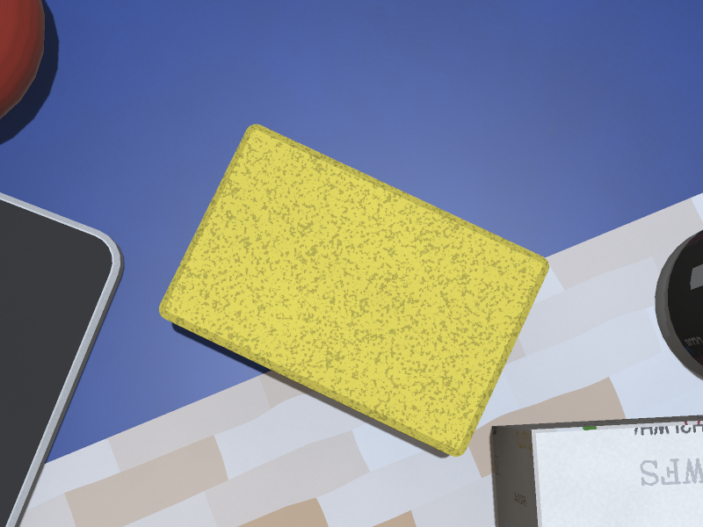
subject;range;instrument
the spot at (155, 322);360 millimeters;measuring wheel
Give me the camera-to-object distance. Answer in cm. 36cm
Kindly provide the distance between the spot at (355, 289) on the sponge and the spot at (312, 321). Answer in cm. 1.4cm
